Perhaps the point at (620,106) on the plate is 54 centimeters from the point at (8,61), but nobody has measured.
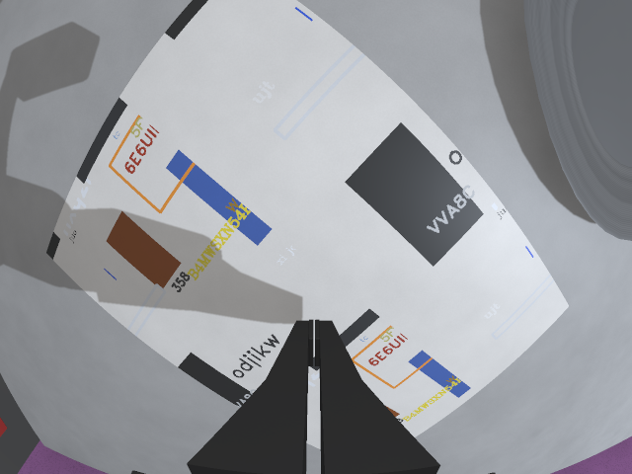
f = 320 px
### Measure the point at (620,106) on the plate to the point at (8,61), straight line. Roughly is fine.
40 centimeters

